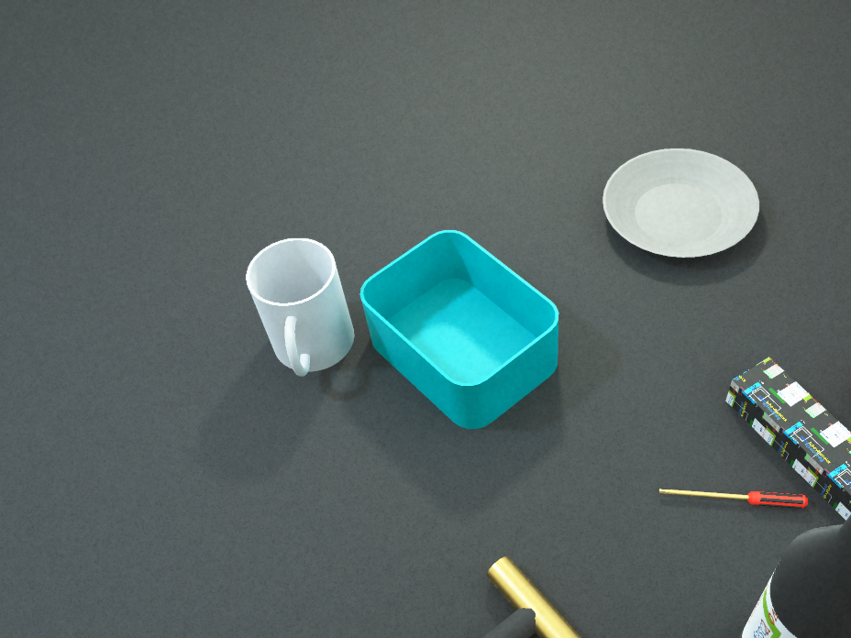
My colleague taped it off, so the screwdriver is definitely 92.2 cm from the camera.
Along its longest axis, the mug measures 15.4 cm.
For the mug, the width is 9.3 cm.
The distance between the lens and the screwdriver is 92.2 cm.
